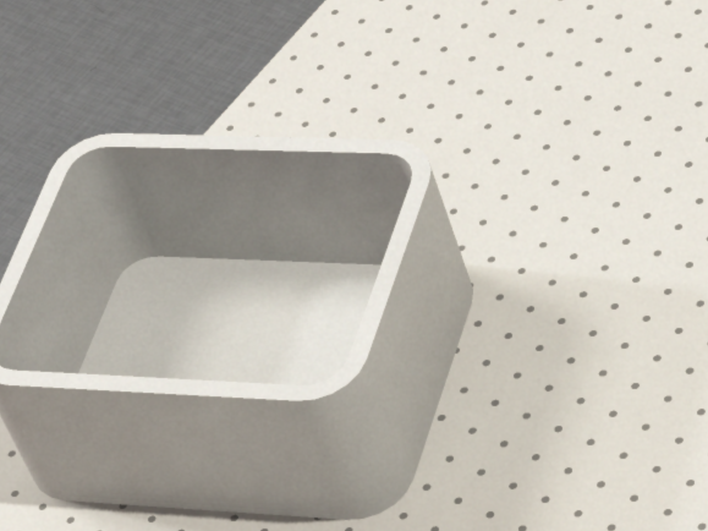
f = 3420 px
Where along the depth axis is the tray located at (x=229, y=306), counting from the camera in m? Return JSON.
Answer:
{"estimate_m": 0.839}
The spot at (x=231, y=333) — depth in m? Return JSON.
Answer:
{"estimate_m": 0.833}
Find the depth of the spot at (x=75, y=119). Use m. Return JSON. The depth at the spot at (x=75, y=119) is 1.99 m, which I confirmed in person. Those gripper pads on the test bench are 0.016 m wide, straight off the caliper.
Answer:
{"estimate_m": 1.99}
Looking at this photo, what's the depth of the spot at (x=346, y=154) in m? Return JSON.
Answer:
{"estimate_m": 0.795}
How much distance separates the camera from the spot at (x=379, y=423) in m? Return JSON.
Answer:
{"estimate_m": 0.759}
